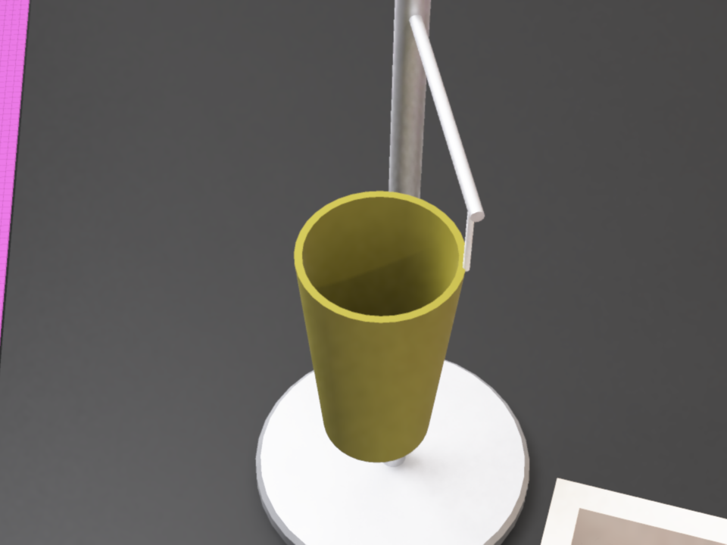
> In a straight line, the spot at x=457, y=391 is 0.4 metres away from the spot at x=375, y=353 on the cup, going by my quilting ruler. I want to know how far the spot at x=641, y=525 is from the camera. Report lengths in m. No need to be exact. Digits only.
0.78
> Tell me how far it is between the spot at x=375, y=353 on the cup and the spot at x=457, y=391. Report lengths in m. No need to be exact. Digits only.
0.4
